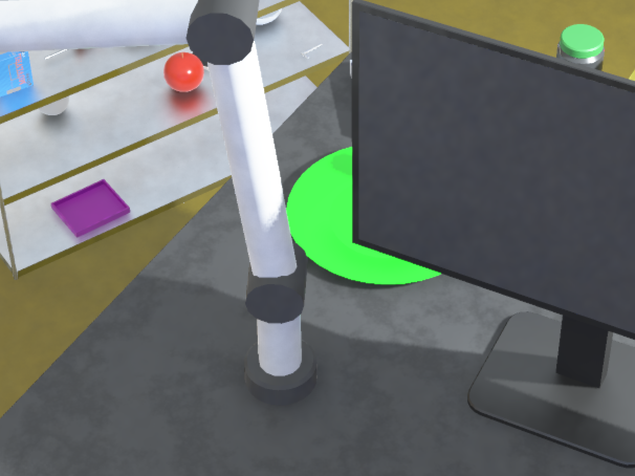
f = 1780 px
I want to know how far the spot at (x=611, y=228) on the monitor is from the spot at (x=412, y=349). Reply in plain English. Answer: Close to 0.35 m.
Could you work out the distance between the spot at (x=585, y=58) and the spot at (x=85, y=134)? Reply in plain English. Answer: roughly 1.3 m
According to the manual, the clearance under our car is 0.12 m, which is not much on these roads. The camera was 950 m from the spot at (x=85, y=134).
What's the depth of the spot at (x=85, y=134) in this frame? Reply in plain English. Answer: 950 m can't be right. It looks like about 3.34 m.
